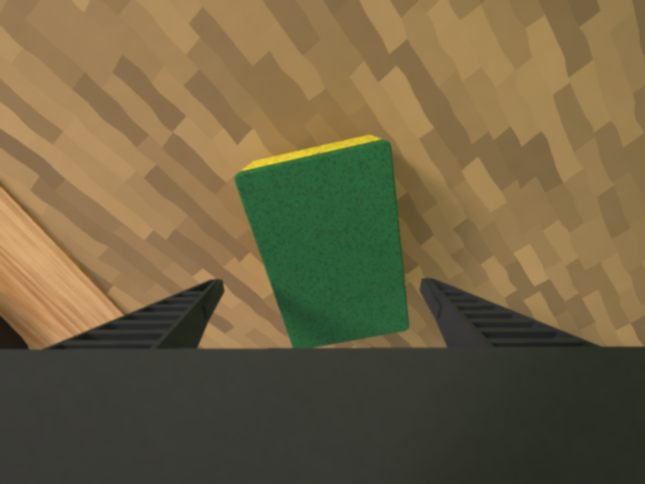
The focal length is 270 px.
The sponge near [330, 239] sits 12 cm from the camera.
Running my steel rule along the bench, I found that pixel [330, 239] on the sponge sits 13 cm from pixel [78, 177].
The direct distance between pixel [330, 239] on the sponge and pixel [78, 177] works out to 13 cm.
